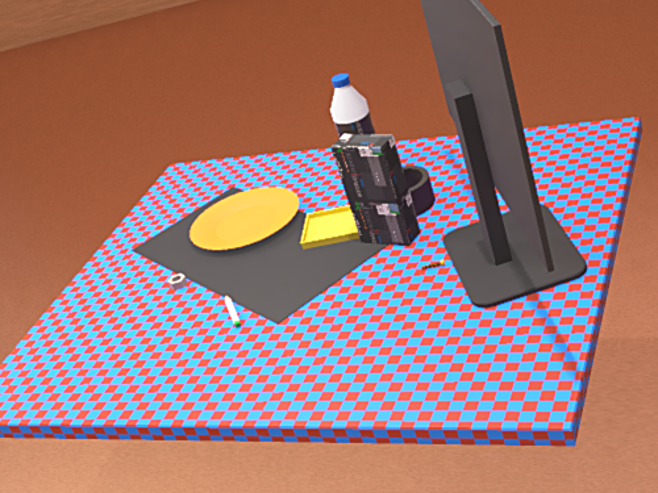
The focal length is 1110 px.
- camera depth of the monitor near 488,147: 4.9 feet
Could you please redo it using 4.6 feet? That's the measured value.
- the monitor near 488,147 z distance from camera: 4.6 feet
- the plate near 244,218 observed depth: 6.1 feet
